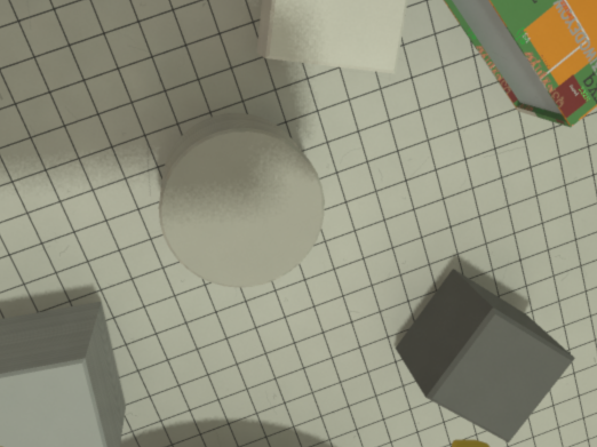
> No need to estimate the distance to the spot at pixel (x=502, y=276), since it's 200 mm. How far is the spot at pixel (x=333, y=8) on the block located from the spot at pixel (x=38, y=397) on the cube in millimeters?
Straight line: 108 mm.
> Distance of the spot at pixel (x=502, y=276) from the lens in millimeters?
It's 200 mm away.
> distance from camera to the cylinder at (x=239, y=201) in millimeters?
155 mm.
